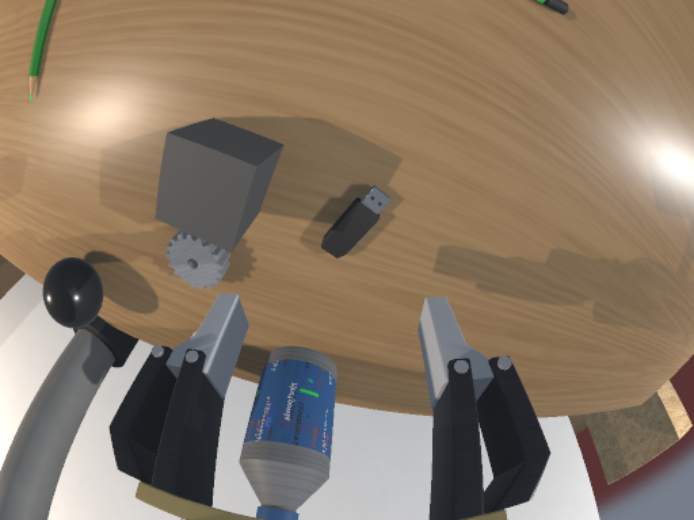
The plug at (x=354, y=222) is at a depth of 159 millimetres.
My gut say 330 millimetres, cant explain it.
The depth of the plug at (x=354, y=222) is 159 millimetres.
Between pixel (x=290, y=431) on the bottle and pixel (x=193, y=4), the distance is 274 millimetres.
